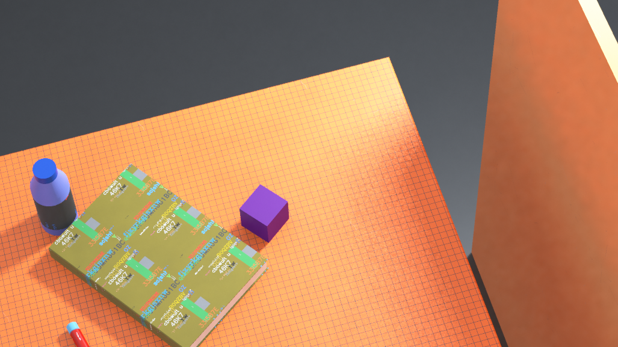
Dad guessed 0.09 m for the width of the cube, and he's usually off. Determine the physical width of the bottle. About 0.05 m
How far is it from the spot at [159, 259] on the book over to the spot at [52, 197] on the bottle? About 0.16 m
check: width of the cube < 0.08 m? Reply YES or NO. YES
